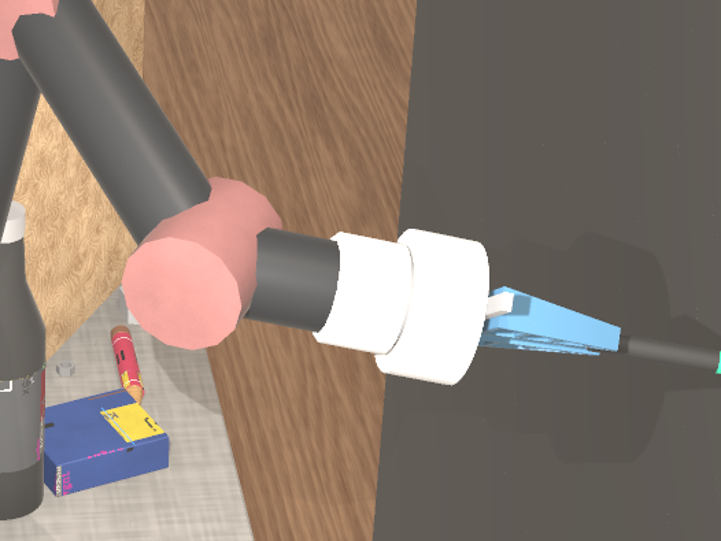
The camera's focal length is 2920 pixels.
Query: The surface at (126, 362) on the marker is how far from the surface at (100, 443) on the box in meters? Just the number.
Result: 0.13
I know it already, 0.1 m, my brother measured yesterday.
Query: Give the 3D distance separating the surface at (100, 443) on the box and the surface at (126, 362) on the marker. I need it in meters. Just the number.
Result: 0.1
